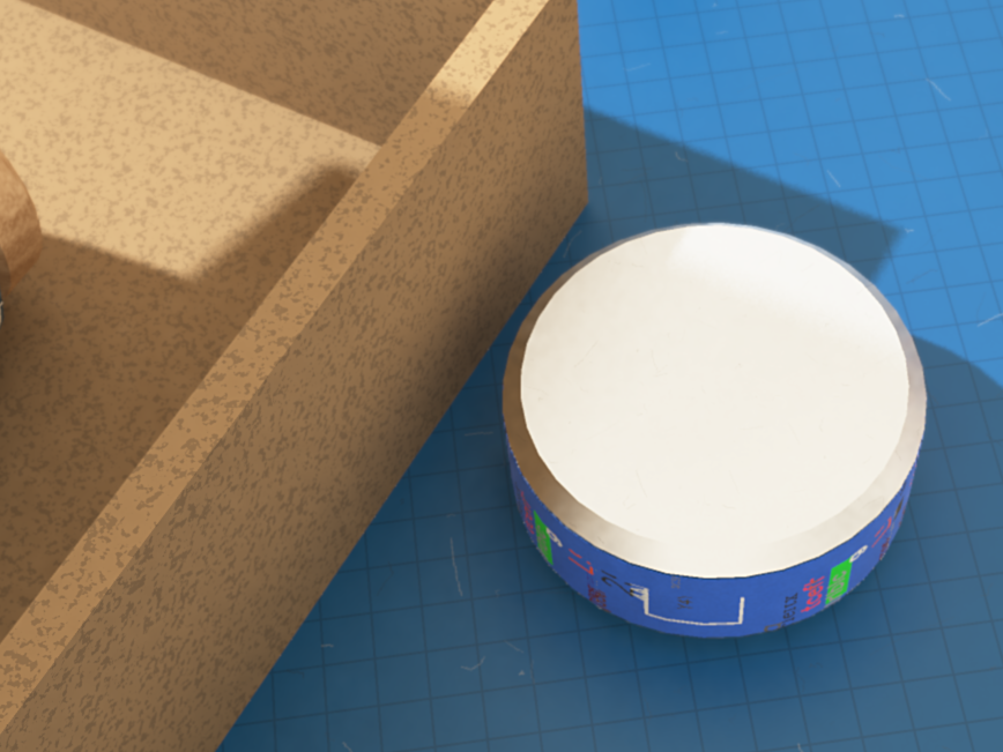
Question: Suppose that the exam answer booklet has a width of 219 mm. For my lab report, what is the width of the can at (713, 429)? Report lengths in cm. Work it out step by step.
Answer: Distance from the camera ≈ 35.4 cm
Opposite edges: (505, 430), (923, 430)
Size in the image = 923 - 505 = 418 px
Focal length ≈ 1800 px
Physical size = distance from the camera * size in the image / focal length = 35.4 * 418 / 1800 = 8.2 cm
